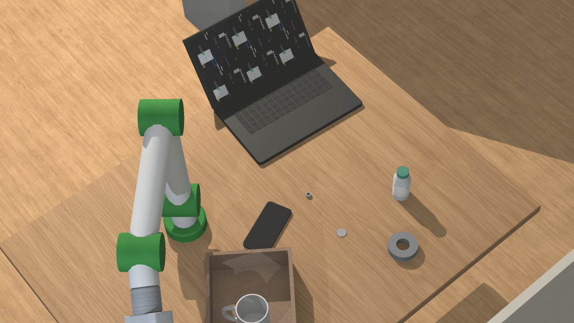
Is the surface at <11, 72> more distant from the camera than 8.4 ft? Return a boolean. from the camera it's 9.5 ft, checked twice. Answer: true
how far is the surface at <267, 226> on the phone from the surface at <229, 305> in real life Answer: 0.7 ft
